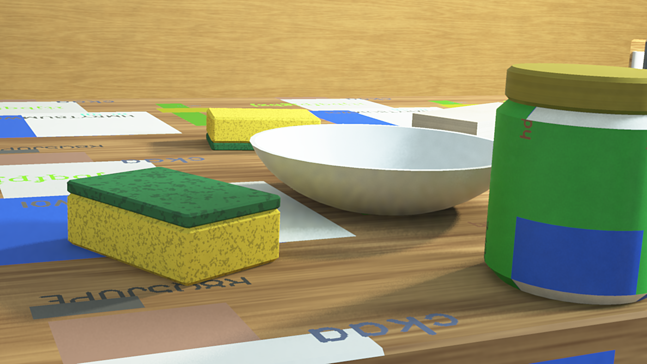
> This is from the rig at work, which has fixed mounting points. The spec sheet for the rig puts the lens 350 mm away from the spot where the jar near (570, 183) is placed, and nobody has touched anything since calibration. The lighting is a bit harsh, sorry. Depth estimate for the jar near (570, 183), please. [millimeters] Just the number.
350
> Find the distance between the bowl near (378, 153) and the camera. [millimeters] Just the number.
594
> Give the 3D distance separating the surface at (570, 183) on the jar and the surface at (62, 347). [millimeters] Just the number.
203
